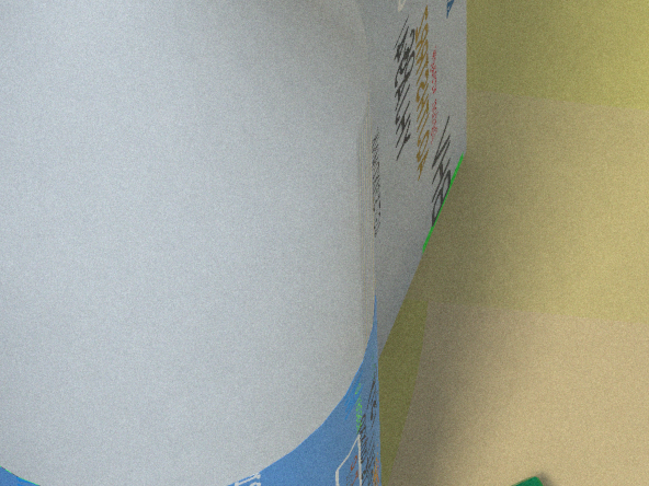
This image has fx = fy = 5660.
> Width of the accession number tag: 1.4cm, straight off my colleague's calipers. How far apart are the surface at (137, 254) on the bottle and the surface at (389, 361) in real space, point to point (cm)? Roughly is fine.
~27cm.
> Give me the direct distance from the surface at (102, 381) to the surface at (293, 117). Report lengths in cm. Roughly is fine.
~6cm.
